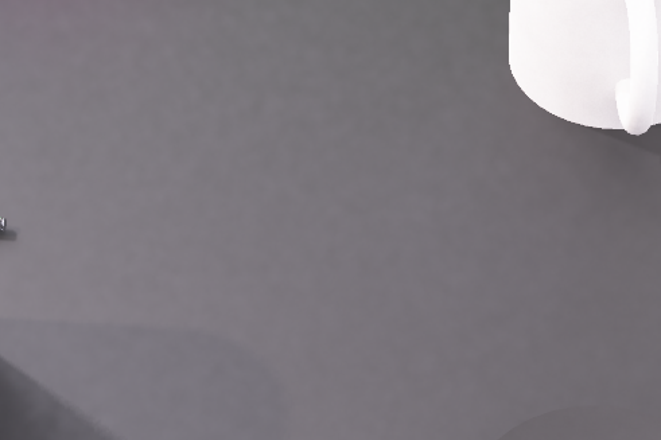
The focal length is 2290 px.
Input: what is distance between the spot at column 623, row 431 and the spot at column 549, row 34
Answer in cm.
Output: Roughly 16.5 cm in a straight line.
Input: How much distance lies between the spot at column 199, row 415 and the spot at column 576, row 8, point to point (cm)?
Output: They're about 20.4 cm apart.
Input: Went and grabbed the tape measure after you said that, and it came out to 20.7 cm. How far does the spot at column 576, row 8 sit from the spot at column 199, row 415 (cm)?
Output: 20.7 cm
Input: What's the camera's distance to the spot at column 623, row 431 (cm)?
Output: The camera is 78.6 cm from the spot at column 623, row 431.
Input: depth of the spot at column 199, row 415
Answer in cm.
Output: The camera is 80.3 cm from the spot at column 199, row 415.
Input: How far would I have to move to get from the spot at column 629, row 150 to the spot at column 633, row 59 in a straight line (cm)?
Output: Straight line: 6.9 cm.
